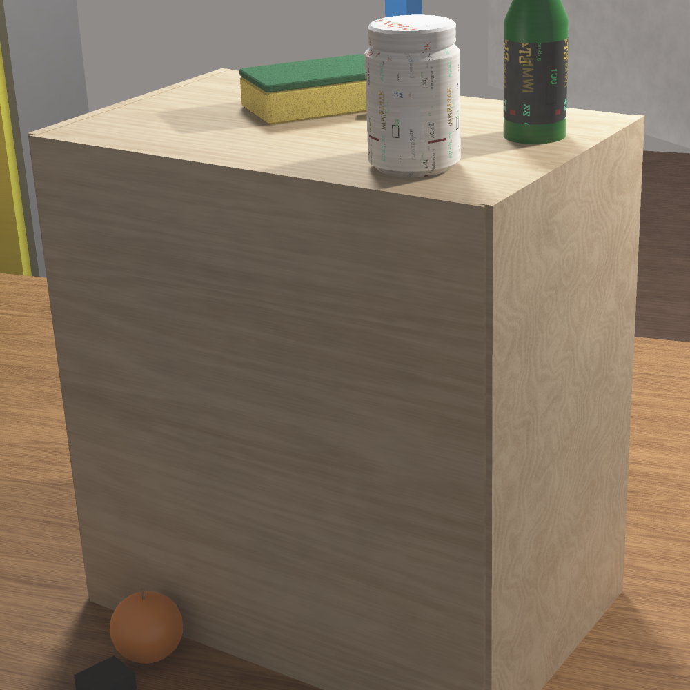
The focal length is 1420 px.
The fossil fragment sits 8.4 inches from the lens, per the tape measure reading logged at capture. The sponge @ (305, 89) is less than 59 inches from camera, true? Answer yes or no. yes
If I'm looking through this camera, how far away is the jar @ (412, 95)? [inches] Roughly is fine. The jar @ (412, 95) sits about 38 inches away.
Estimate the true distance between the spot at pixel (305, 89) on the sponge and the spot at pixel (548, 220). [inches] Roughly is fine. About 10 inches apart.
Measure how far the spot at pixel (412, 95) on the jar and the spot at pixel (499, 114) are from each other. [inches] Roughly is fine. Somewhere around 8 inches.
